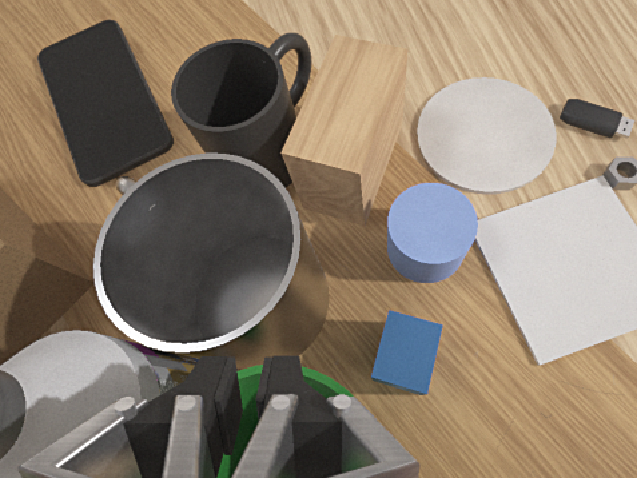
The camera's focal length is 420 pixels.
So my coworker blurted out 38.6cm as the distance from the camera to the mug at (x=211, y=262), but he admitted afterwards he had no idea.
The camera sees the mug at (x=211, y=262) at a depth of 28.7cm.
